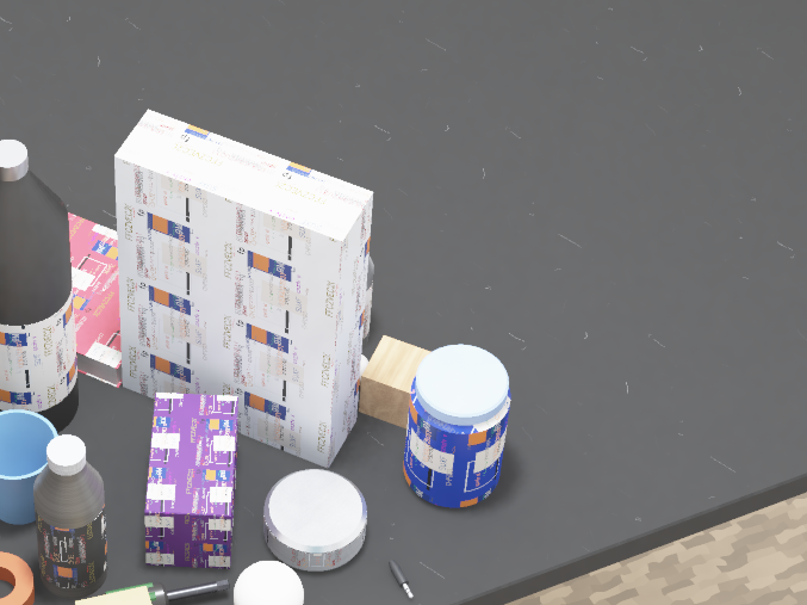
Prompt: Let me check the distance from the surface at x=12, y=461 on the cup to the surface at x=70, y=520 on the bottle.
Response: 0.16 m.

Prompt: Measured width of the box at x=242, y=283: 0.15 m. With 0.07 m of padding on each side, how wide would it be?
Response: 0.29 m.

